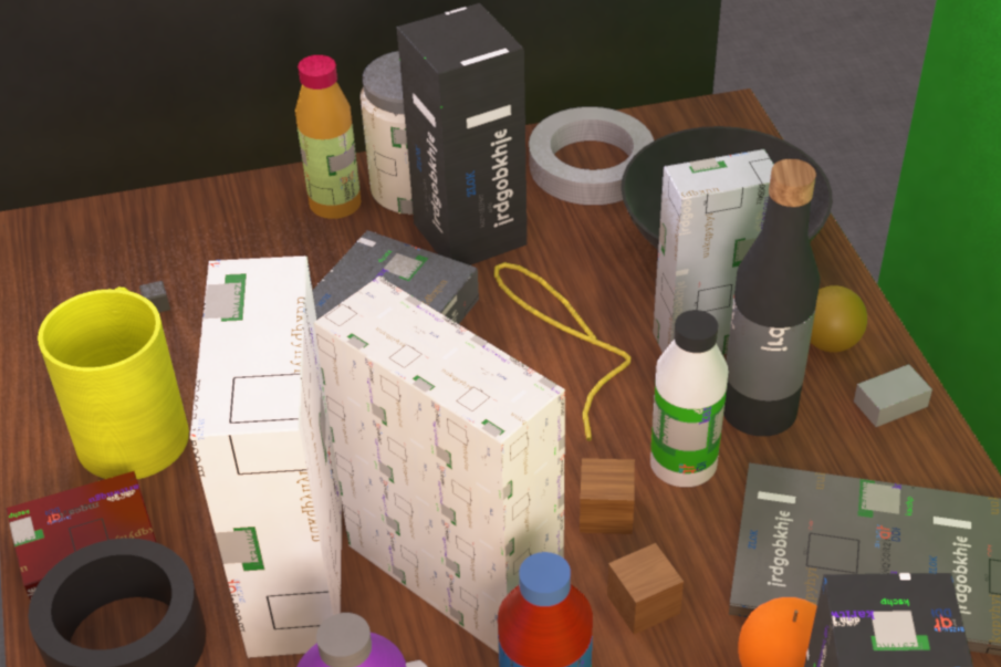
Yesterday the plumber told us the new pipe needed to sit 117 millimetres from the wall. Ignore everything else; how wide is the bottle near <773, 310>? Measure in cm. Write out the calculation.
Depth ≈ 107.6 cm
Opposite edges: (735, 290), (815, 304)
Apparent size = √((815 − 735)² + (304 − 290)²) = 81 px
Focal length ≈ 1510 px
Real size = depth × apparent size / focal length = 107.6 × 81 / 1510 = 5.8 cm
